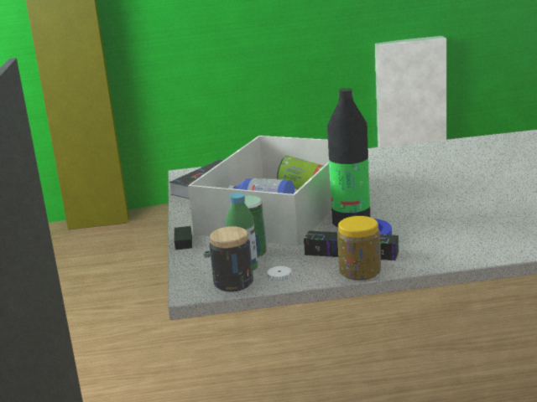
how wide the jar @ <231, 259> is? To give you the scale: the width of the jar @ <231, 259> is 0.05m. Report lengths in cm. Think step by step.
True size = 5.0 cm (your figure)
Answer: 5.0 cm
